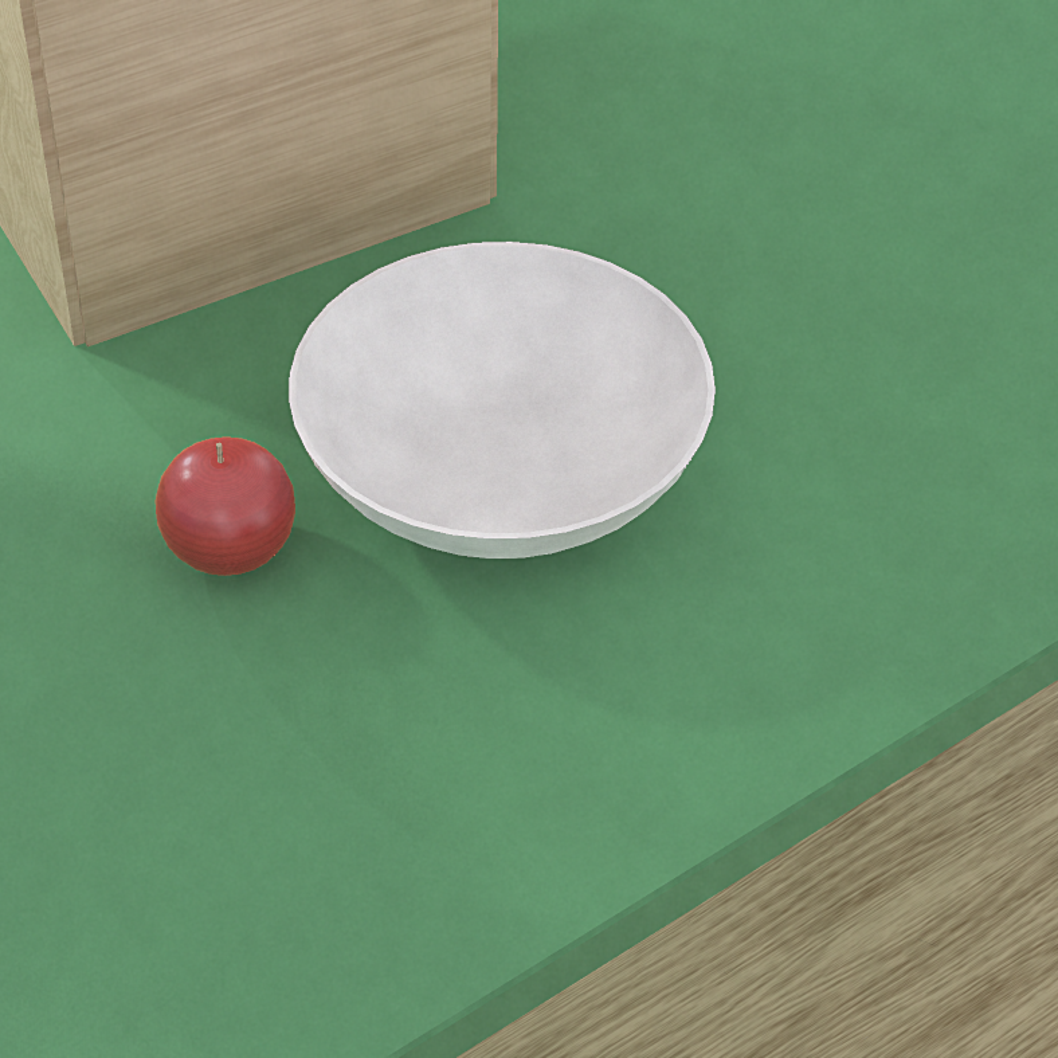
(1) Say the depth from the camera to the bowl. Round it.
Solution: 46 inches.
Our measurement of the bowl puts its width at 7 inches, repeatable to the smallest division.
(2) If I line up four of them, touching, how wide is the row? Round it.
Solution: 28 inches.
